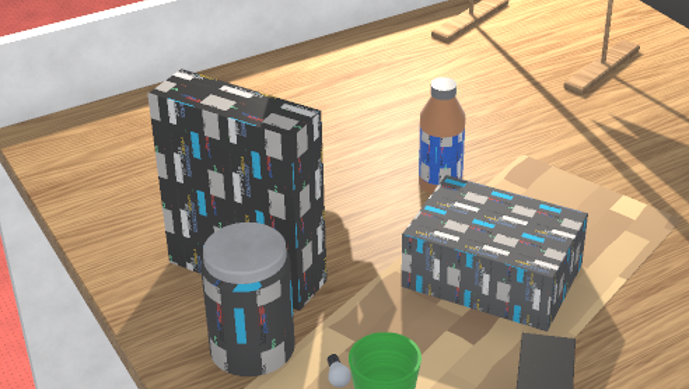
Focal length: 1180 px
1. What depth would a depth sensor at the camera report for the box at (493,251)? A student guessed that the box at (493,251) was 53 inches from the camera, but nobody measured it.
48 inches
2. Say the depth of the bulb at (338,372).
46 inches
